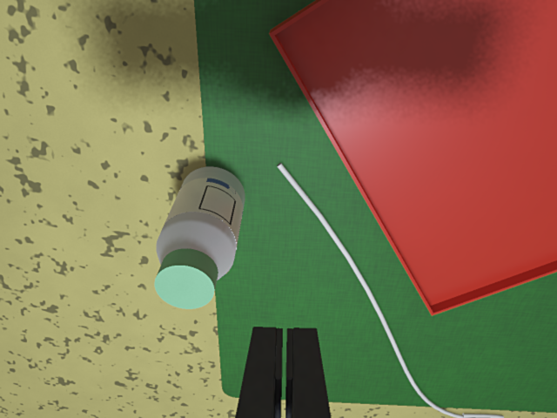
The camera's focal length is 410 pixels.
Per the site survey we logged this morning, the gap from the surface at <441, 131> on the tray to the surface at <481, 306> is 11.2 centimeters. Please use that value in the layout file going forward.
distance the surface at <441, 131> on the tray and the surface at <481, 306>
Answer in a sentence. From the surface at <441, 131> on the tray to the surface at <481, 306> it is 11.2 centimeters.
